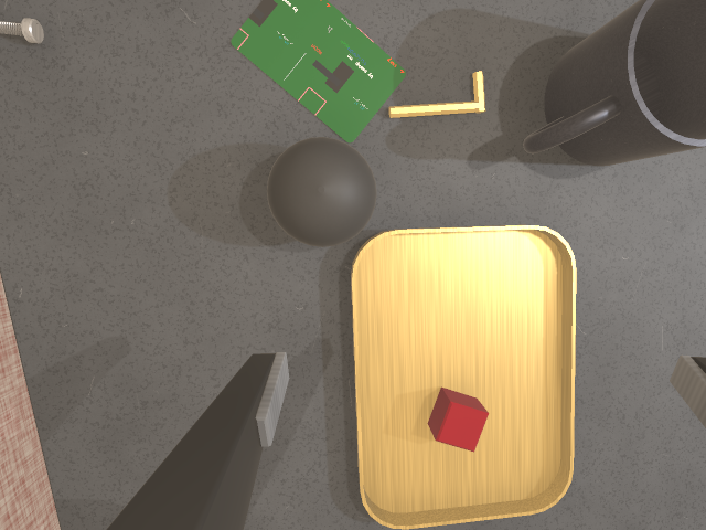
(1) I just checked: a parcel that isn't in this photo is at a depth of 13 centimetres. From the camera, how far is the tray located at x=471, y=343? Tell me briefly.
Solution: It's about 27.8 centimetres away.
